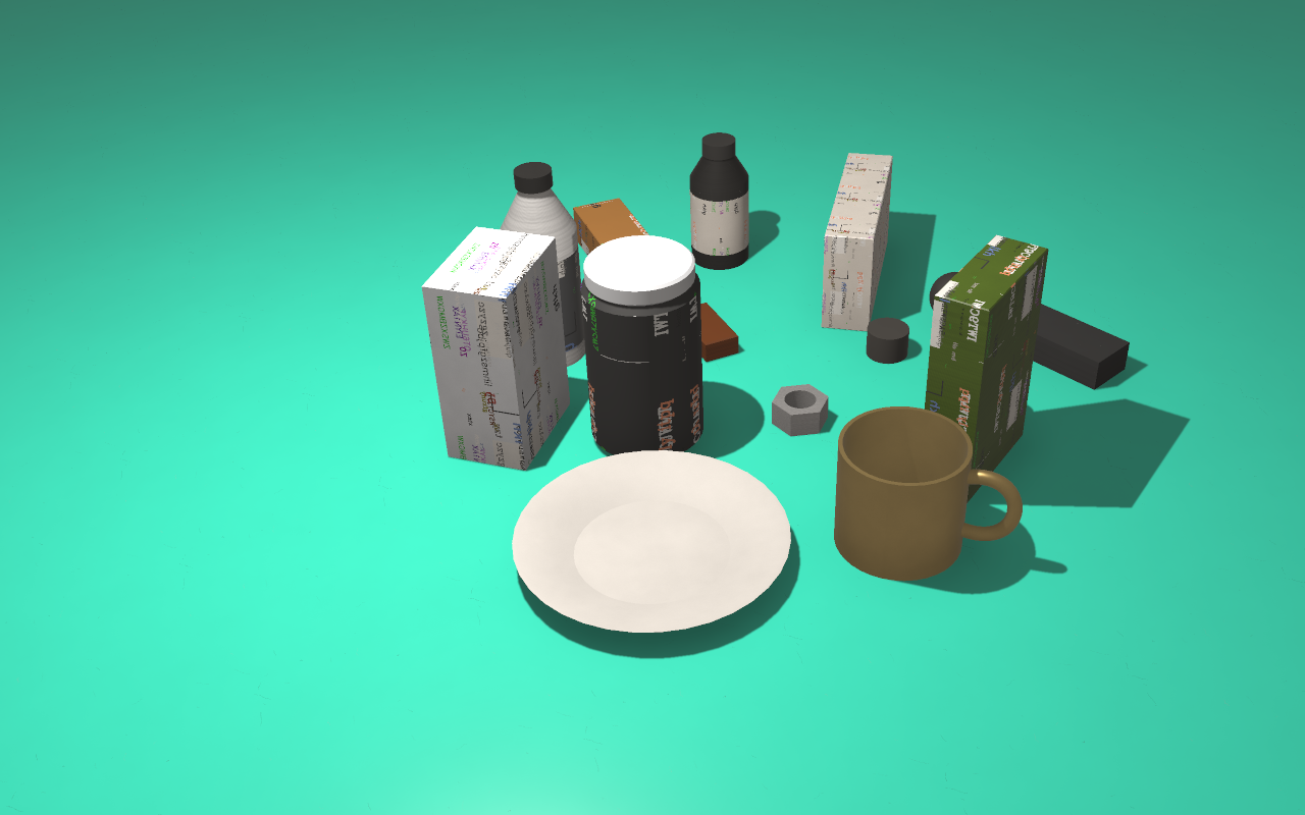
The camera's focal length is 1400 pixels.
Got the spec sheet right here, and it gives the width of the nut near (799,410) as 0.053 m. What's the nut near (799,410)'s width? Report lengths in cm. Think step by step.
Physical size = 5.3 cm (from the question)
So the width is 5.3 cm.
